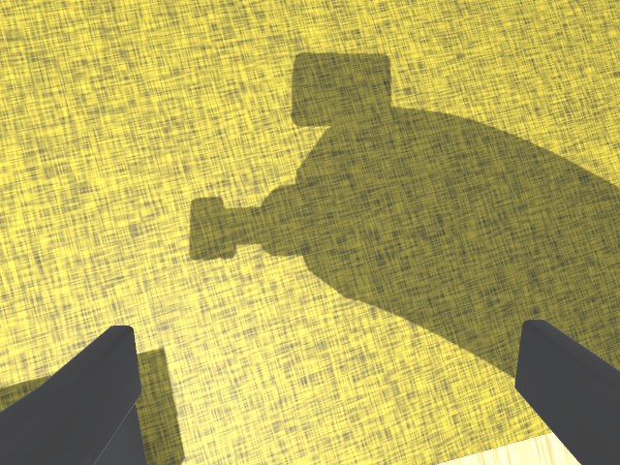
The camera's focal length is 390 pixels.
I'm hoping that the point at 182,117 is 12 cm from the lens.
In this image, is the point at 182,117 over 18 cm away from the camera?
yes
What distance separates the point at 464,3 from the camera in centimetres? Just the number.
26
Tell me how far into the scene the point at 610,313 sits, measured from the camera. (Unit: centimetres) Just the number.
25
